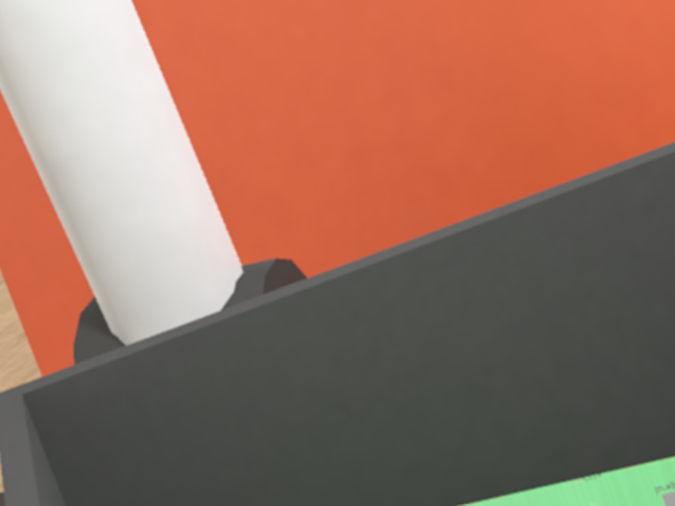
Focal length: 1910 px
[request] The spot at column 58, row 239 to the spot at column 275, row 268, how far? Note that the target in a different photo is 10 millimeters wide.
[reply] 448 millimeters
